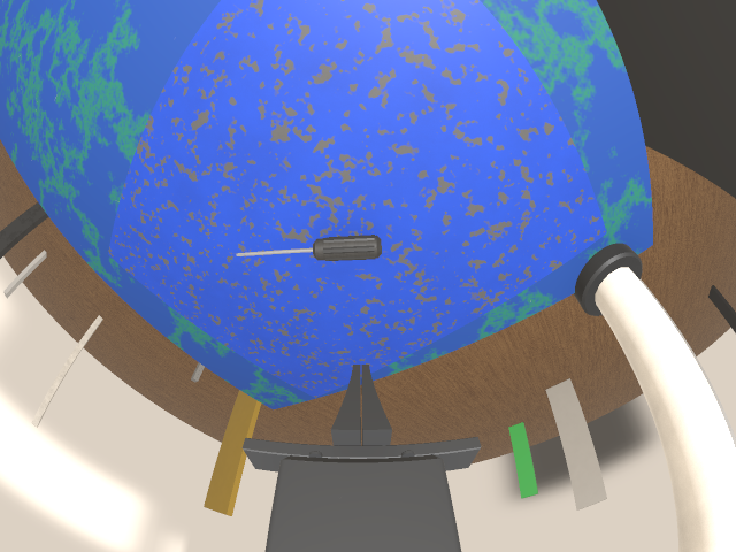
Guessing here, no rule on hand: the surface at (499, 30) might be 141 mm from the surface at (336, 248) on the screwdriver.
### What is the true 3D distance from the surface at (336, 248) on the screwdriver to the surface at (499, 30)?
~207 mm

